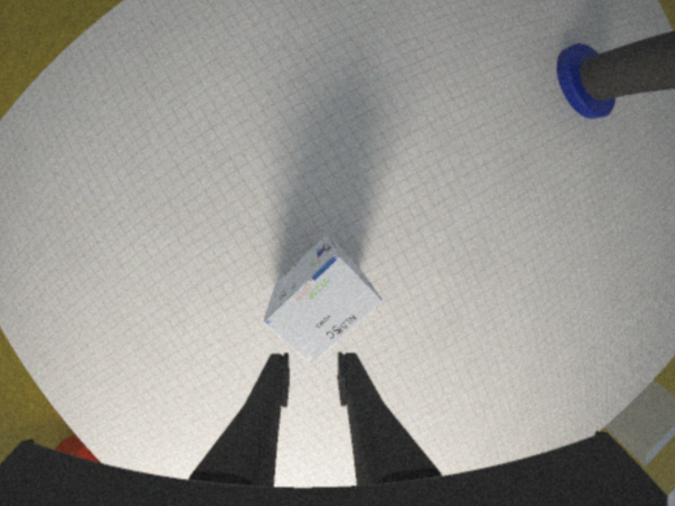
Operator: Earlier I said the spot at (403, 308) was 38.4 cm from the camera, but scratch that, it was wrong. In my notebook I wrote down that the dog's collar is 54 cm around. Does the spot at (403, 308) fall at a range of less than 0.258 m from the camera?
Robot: No.
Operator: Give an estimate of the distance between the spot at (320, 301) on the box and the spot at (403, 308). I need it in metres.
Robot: 0.132 m.
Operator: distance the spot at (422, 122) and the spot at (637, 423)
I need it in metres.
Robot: 1.729 m.
